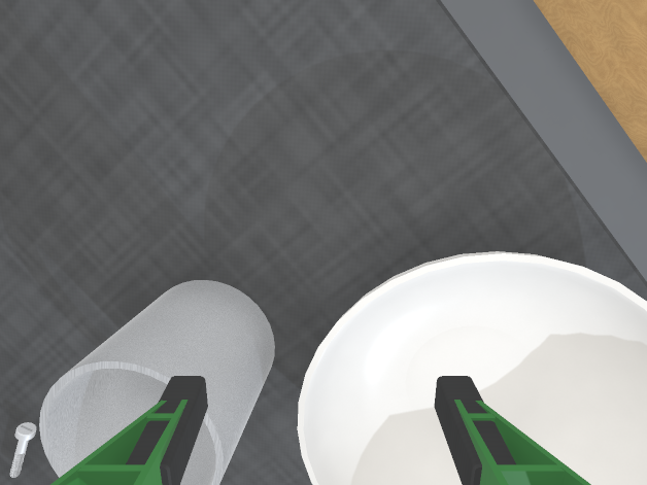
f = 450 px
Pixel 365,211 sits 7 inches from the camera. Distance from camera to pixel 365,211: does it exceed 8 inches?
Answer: no
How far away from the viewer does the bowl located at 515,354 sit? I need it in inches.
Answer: 7 inches
